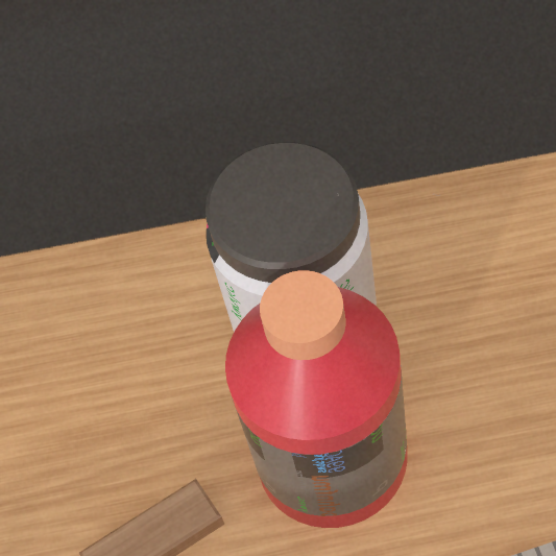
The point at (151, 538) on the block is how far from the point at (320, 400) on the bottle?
5 inches
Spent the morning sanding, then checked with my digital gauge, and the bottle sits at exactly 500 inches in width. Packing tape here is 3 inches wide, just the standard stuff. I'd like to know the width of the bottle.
It looks closer to 2.6 inches, so I'd double-check that 500 inches.
